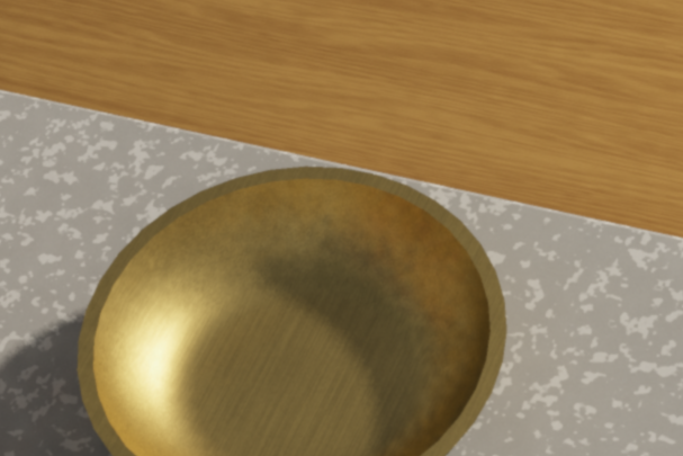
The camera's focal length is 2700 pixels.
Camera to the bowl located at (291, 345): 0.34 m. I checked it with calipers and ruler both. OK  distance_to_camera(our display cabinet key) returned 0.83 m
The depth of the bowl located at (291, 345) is 0.34 m.
